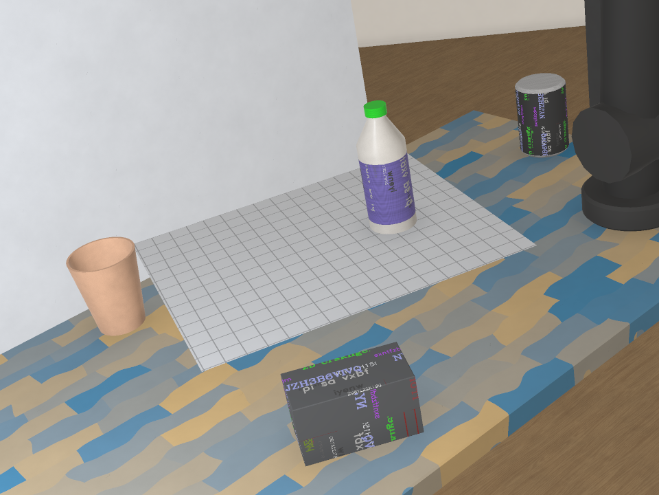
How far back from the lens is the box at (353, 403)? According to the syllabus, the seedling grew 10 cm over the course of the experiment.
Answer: 98.7 cm
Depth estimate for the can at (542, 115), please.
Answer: 148.8 cm
